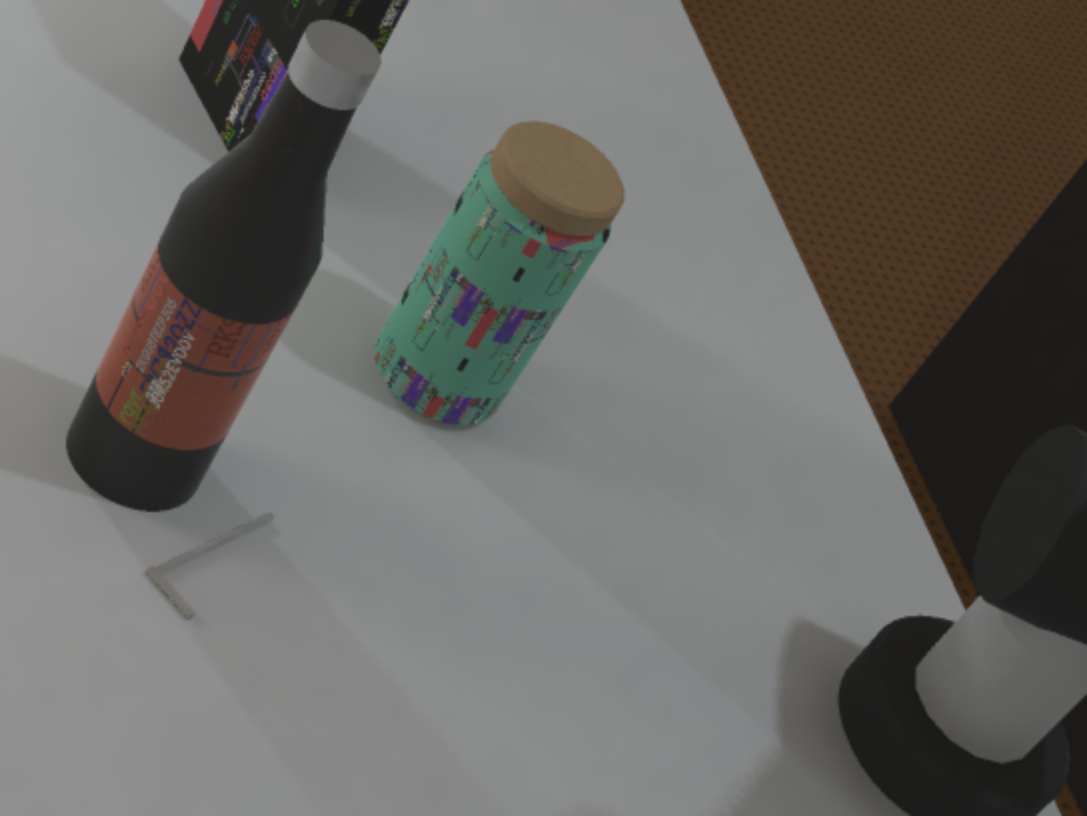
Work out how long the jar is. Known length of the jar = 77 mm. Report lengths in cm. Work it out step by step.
Real size = 7.7 cm (as stated)
No estimate is needed, so the answer is 7.7 cm.
